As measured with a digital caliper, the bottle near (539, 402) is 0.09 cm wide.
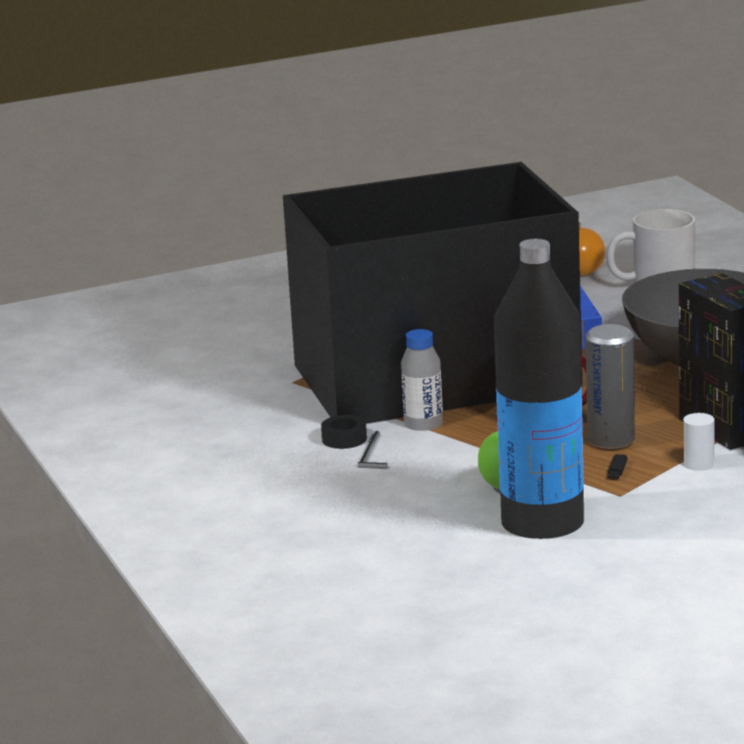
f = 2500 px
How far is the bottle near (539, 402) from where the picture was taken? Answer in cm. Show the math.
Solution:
0.09 cm can't be right, so I'll go by the picture.
Physical size ≈ 8.6 cm
Endpoints: (496, 390), (581, 387)
Size in the image = √((581 - 496)² + (390 - 387)²) = 85 px
Distance = focal length · physical size / size in the image = 2500 · 8.6 / 85 = 252.9 cm
